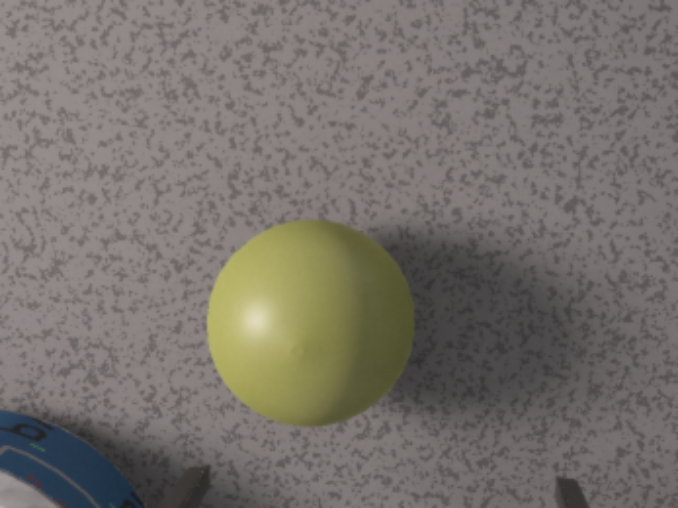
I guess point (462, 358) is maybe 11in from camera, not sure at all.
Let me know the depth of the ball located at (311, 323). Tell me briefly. 6.5in.
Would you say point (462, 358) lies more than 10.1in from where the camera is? no
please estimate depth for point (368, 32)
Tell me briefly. Maybe 7.8in.
